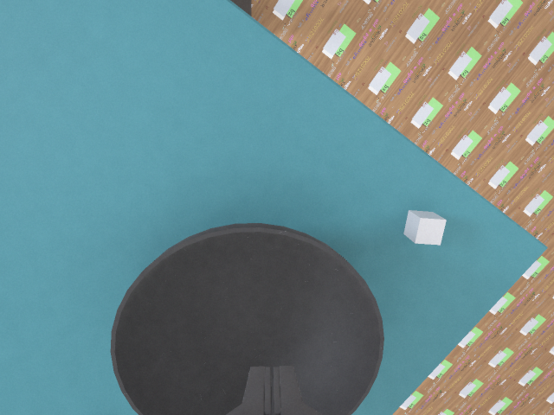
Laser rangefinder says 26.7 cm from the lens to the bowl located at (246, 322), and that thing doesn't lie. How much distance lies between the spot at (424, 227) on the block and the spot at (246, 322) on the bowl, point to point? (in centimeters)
14.9 cm

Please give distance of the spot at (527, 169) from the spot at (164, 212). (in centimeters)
Straight line: 111.8 cm.

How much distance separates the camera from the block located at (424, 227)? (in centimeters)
That's 23.8 cm.

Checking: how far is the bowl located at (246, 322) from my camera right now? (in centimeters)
The stated value is 26.7 cm.

